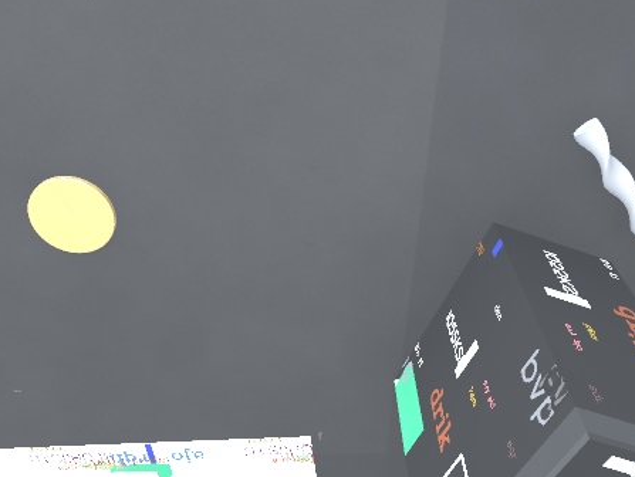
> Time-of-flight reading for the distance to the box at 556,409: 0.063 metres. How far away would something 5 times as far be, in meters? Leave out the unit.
0.315
